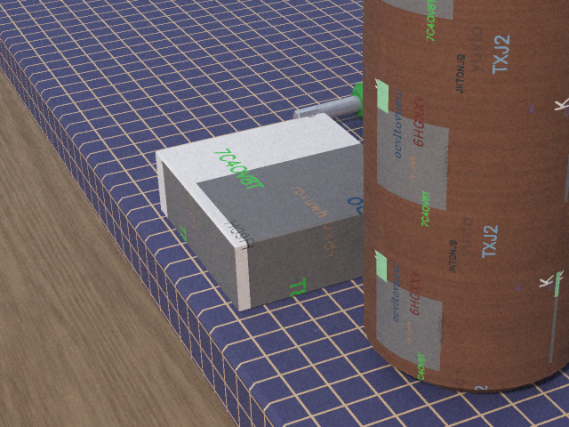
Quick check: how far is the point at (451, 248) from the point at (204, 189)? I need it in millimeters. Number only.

124

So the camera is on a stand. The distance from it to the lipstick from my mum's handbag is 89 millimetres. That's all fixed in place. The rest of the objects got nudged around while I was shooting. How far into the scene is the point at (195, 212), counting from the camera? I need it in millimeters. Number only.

430

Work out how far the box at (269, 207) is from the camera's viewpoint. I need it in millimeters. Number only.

418

